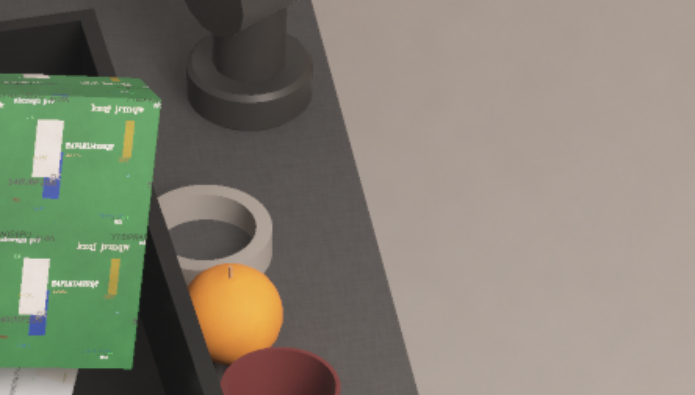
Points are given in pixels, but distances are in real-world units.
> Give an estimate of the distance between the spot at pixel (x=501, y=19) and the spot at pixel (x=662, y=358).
approx. 57 centimeters
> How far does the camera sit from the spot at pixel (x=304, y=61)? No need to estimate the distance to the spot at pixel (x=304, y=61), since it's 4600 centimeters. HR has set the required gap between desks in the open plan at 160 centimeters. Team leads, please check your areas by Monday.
About 301 centimeters, going by the photo. Is 4600 centimeters a typo?
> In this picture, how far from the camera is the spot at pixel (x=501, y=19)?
approx. 428 centimeters
